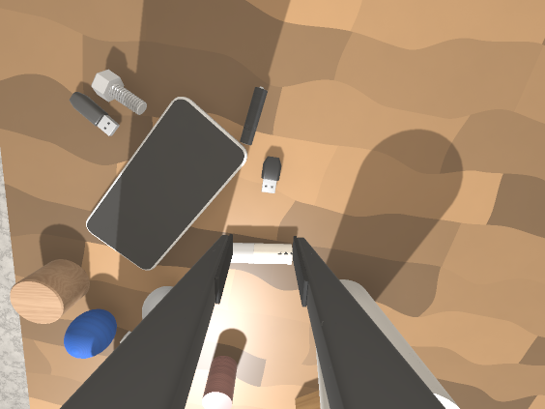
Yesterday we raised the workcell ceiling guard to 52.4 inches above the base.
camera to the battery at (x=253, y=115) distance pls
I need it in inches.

Its depth is about 7.3 inches.

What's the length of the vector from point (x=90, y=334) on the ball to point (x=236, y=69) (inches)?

10.6 inches or so.

